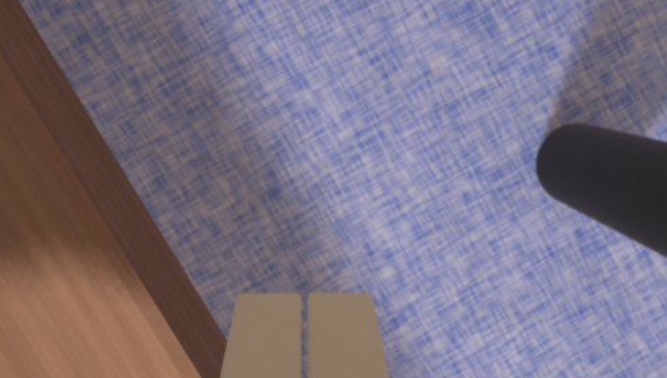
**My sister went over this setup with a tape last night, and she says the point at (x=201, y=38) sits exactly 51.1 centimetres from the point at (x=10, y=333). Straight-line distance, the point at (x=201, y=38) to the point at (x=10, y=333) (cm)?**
51.1

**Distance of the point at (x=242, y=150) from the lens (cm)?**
59.6

